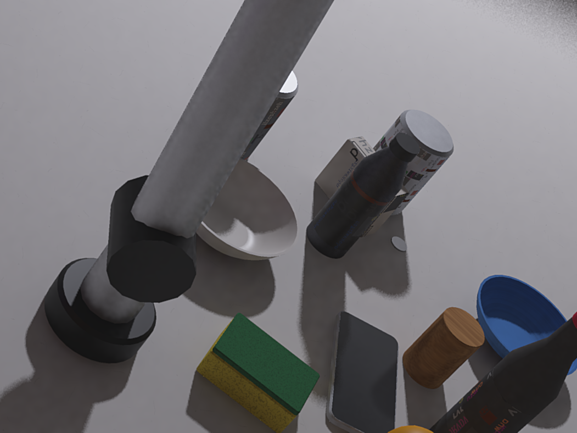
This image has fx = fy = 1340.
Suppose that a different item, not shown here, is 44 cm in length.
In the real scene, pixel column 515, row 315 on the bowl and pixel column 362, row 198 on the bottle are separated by 28.4 cm, point to point.
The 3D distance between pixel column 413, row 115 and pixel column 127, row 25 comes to 34.8 cm.
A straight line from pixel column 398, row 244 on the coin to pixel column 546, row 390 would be 34.9 cm long.
